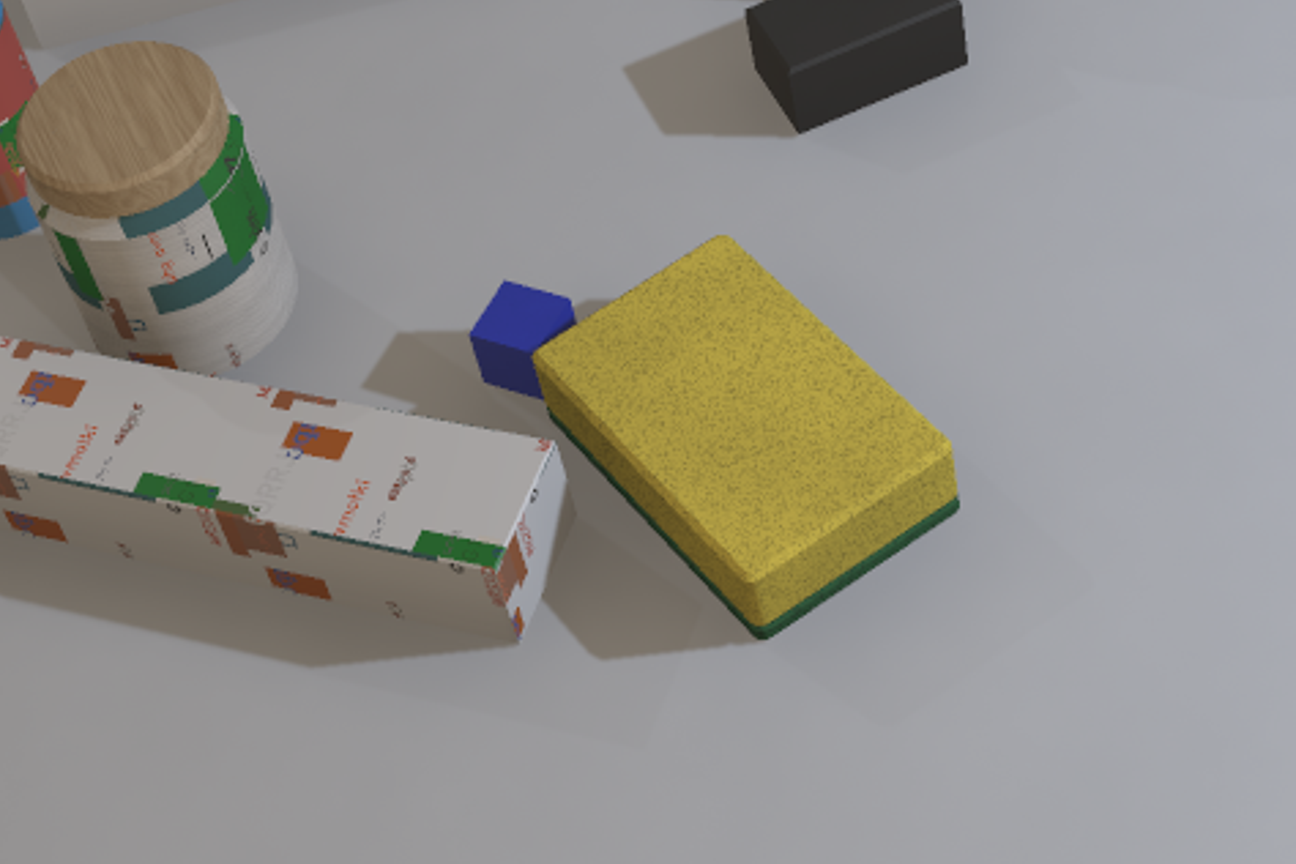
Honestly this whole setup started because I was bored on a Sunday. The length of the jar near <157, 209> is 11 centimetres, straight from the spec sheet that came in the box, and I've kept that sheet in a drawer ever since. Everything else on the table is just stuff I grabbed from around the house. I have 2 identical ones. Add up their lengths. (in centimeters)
22 centimetres
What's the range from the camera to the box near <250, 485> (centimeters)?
88.4 centimetres
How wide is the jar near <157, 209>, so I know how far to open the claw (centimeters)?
6.9 centimetres
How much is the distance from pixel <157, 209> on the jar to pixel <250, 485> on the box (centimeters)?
9.2 centimetres
